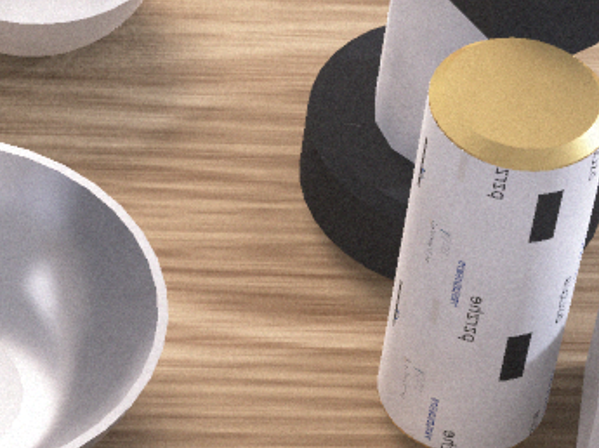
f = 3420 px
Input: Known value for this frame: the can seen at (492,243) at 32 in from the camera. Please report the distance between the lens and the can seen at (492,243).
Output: The stated value is 32 in.
